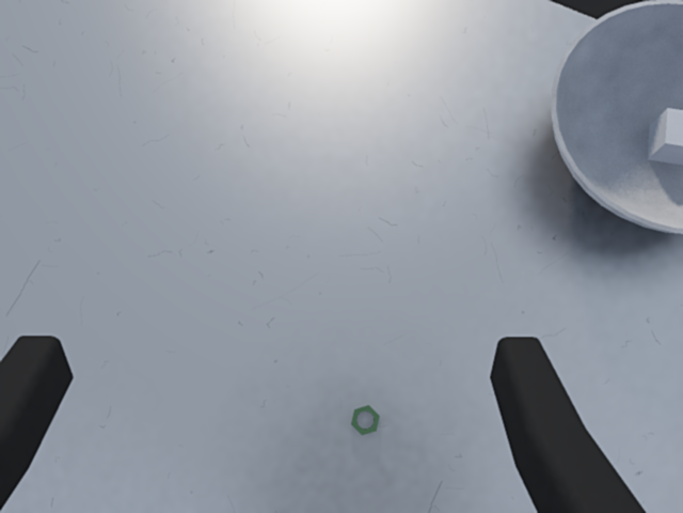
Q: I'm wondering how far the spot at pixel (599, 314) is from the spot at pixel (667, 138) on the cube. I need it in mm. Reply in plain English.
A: It's about 121 millimeters.
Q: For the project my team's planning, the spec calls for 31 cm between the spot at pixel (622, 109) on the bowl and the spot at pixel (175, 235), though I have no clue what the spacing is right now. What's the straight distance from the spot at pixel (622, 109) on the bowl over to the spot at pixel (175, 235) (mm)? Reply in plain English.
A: Estimated: 323 millimeters.
